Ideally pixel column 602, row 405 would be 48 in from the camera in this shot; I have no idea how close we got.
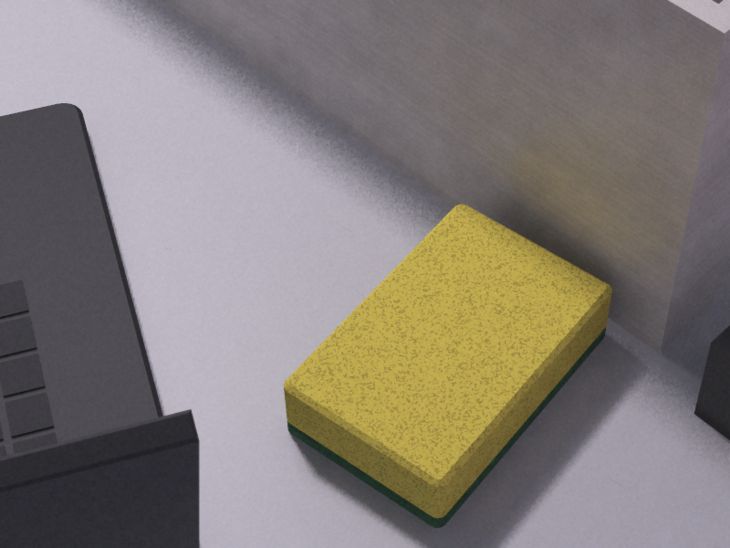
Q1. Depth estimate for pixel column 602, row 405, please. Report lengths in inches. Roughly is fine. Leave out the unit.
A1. 25

